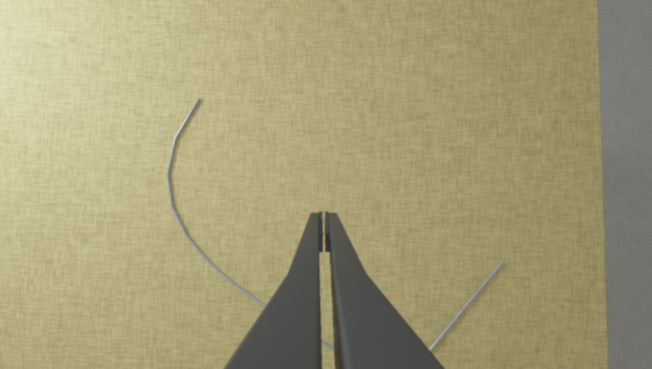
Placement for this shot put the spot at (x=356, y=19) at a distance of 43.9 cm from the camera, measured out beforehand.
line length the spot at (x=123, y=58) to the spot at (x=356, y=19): 27.5 cm
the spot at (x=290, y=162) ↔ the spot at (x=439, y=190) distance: 17.3 cm
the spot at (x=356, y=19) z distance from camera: 43.9 cm
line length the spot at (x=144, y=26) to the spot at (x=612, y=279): 152.6 cm
